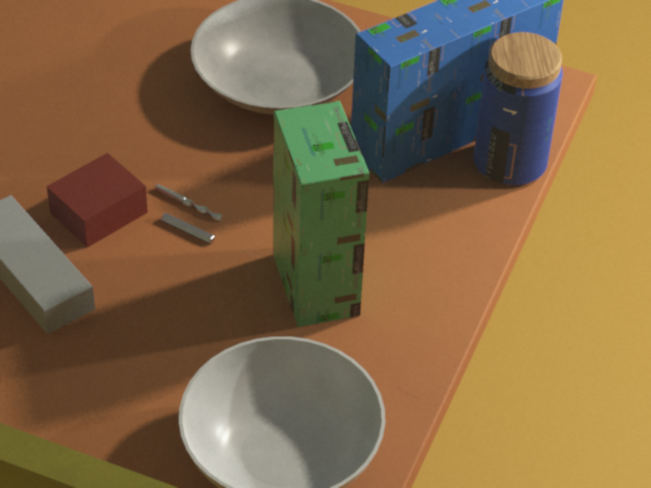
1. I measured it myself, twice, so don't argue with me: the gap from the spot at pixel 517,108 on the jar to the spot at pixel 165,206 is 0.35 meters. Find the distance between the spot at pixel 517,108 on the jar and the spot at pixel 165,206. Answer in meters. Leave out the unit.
0.35
